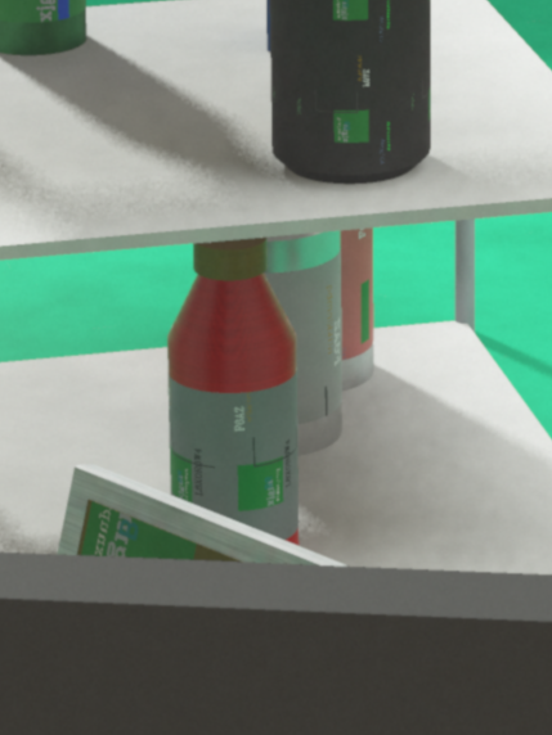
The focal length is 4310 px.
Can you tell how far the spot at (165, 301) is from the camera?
Estimated at 2.08 m.
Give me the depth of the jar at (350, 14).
Approximately 1.68 m.
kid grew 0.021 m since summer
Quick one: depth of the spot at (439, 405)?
It's about 1.94 m away.
